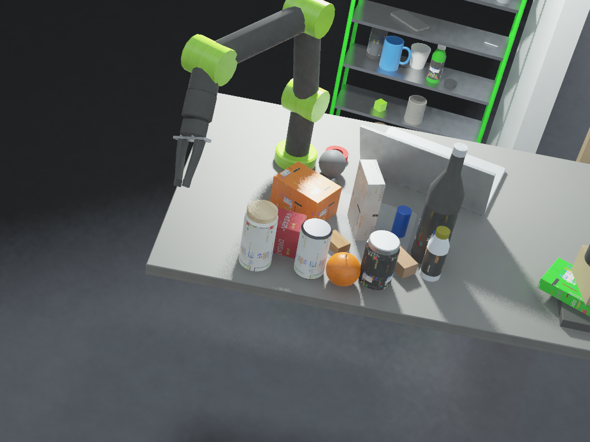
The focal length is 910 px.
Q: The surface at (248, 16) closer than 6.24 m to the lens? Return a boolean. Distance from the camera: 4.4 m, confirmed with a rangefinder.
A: True
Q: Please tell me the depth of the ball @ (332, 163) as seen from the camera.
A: 2.2 m.
